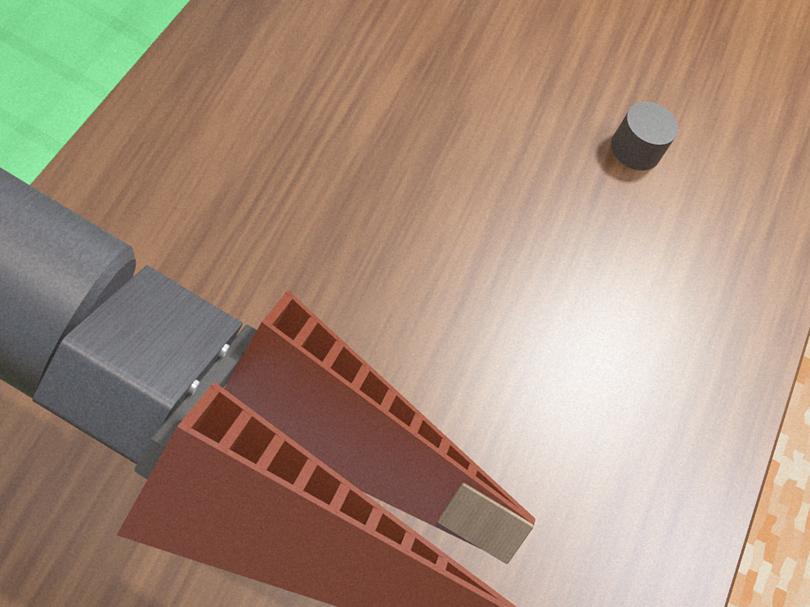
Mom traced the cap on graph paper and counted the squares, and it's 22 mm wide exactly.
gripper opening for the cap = 22 mm
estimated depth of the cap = 648 mm
